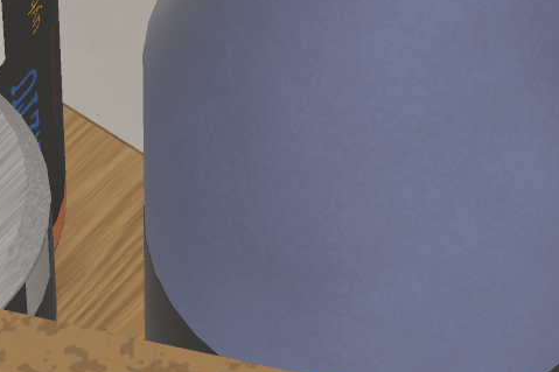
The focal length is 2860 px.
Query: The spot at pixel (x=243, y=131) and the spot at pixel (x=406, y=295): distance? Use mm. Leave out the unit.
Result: 33
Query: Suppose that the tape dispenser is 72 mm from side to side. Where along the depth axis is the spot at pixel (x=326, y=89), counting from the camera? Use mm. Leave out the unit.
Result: 386
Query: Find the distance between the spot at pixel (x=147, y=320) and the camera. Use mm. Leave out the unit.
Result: 458
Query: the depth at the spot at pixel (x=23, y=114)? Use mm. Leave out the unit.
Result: 574
